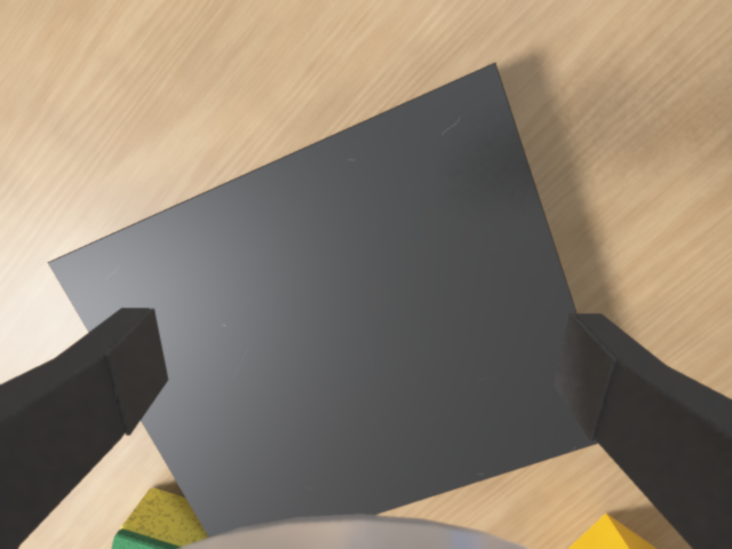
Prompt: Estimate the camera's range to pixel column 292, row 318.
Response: 0.222 m.

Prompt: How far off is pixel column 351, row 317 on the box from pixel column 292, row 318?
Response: 0.031 m.

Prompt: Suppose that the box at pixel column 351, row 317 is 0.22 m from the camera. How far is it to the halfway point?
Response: 0.11 m.

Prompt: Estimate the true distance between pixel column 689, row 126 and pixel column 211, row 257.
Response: 0.255 m.

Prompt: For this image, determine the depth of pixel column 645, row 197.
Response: 0.231 m.

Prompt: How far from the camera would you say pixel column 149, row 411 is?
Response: 0.237 m.

